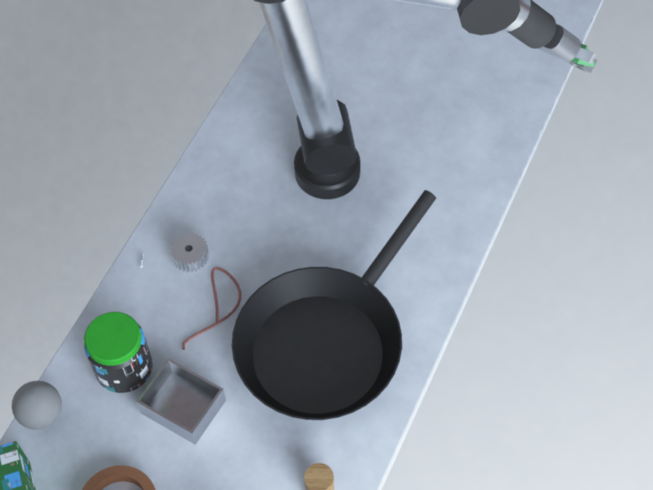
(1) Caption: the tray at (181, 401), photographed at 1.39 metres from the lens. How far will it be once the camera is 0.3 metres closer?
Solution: 1.09 metres.
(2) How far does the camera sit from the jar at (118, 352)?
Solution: 1.33 metres.
